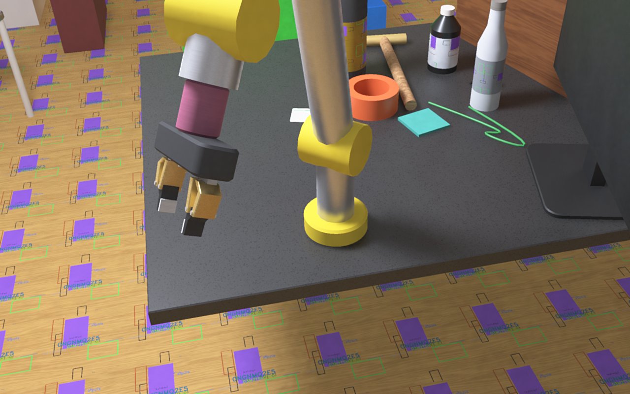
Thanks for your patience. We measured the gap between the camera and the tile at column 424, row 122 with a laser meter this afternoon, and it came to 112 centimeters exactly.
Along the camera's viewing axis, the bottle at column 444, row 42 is 122.2 centimeters out.
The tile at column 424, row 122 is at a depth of 112 centimeters.
